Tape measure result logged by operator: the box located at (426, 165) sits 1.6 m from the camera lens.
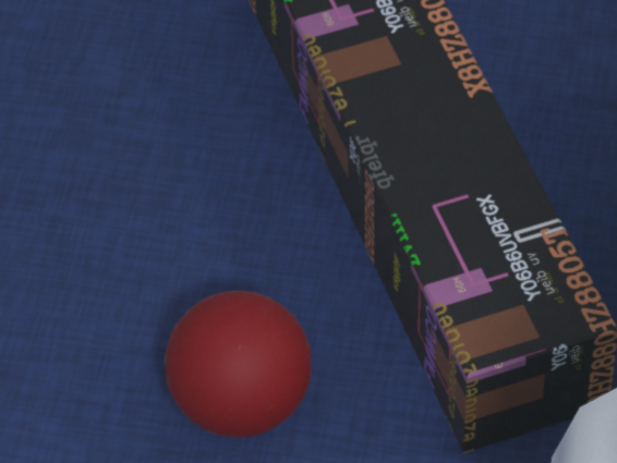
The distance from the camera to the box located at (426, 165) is 1.6 m.
